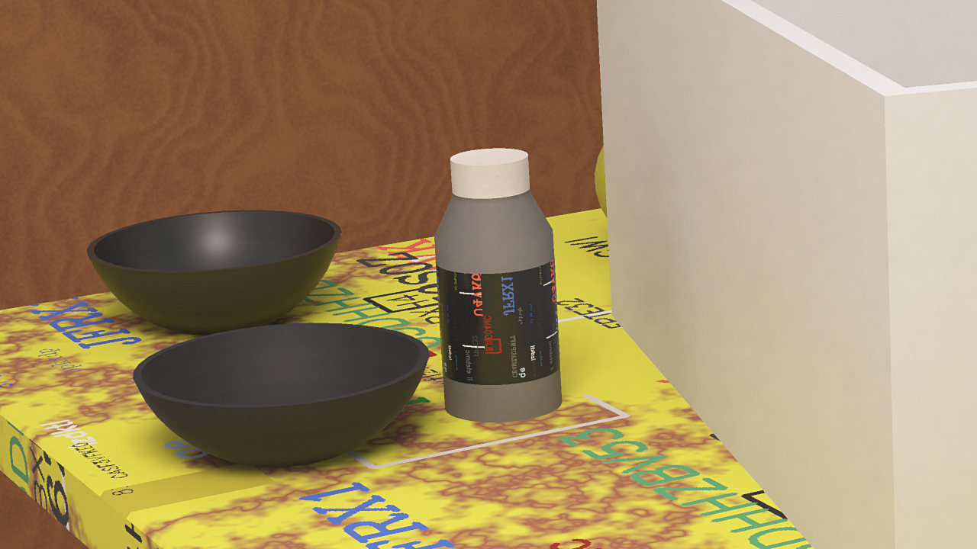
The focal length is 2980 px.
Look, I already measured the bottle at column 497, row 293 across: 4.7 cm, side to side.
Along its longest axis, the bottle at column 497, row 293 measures 11 cm.
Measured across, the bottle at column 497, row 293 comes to 4.7 cm.
